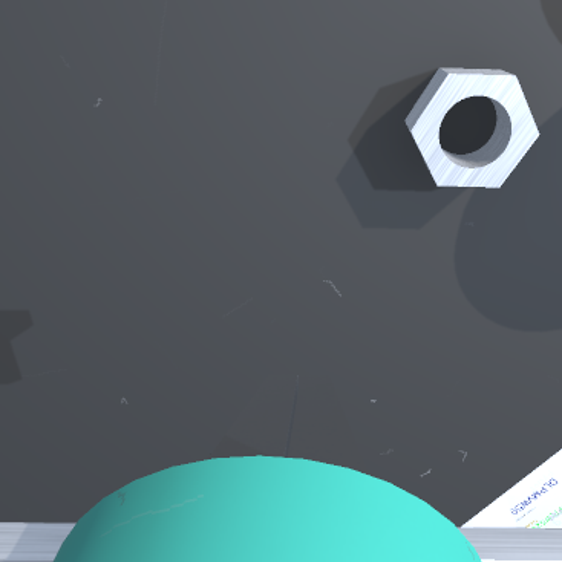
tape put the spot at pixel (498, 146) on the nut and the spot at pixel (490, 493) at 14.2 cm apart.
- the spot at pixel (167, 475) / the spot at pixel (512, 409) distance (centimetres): 18.2
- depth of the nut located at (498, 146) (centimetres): 15.6
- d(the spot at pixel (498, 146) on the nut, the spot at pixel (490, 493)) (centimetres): 14.2
